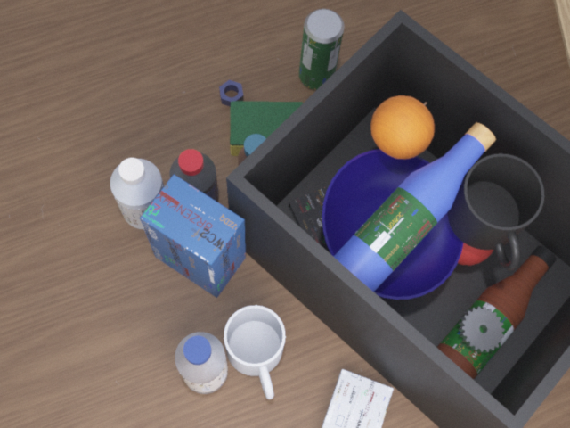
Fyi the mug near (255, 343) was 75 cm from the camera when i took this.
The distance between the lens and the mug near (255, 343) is 75 cm.
